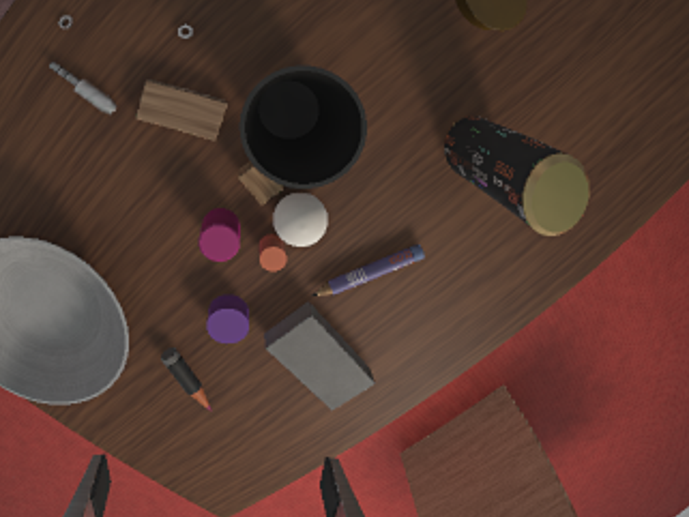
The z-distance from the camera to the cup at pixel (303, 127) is 35.3 centimetres.
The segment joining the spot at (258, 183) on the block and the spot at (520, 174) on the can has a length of 18.7 centimetres.
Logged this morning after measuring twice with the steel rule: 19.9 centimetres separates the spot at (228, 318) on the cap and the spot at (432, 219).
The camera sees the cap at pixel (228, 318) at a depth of 38.7 centimetres.
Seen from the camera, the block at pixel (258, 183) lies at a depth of 34.5 centimetres.
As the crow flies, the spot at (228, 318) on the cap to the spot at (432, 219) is 19.9 centimetres.
